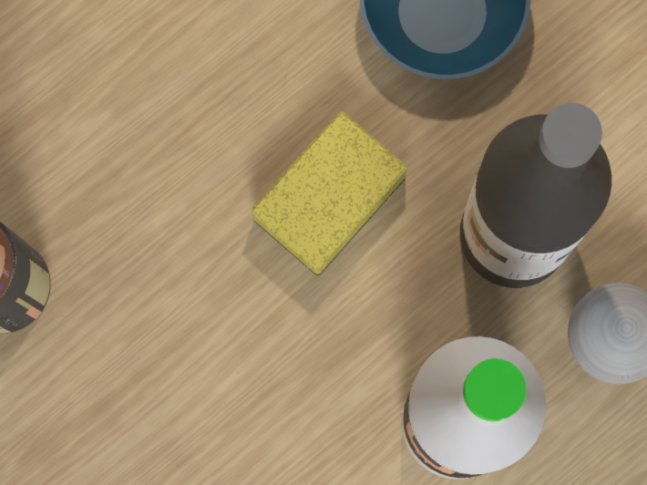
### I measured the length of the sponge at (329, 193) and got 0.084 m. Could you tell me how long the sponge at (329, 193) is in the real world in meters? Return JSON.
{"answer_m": 0.084}

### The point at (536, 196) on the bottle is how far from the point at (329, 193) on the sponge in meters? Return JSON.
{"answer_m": 0.201}

